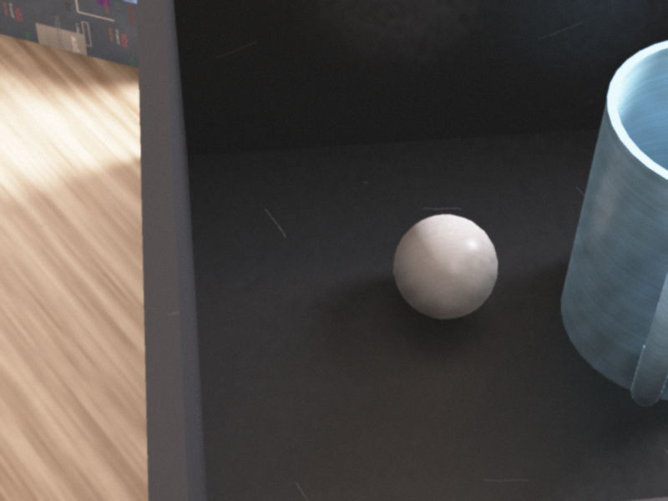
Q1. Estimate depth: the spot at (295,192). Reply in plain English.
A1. The camera is 555 mm from the spot at (295,192).

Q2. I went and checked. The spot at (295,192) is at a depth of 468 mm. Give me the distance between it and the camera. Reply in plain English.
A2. The answer is 468 mm.

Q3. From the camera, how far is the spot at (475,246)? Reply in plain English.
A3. Depth: 410 mm.

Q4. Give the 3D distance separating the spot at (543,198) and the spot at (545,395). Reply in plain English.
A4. I get 87 mm.

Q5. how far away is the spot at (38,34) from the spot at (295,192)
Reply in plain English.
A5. I get 133 mm.

